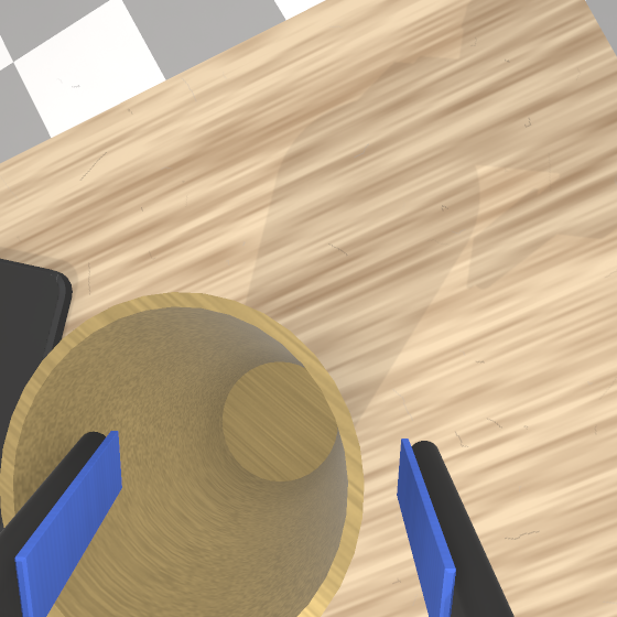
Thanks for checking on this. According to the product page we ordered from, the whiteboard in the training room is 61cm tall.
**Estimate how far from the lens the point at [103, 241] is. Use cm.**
23.1cm

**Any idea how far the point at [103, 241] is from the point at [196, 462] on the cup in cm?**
10.7cm

